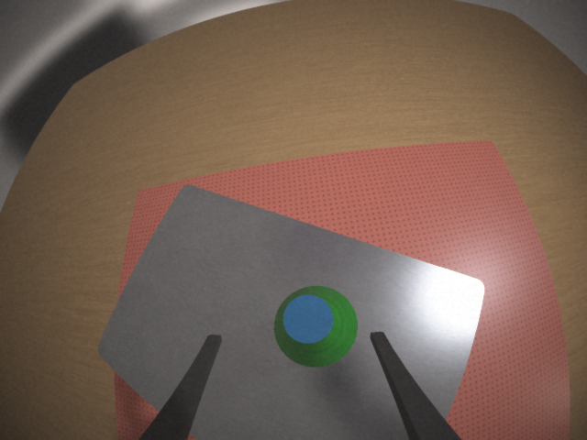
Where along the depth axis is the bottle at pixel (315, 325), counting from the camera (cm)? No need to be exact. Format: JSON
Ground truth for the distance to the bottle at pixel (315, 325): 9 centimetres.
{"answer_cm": 9}
